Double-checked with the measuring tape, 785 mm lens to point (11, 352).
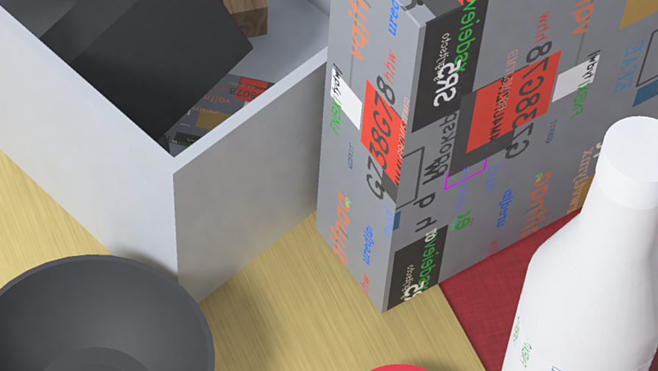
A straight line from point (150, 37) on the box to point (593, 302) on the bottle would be 272 mm long.
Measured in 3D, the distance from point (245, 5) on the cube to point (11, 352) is 243 mm.
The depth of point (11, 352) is 785 mm.
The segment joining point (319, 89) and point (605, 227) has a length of 200 mm.
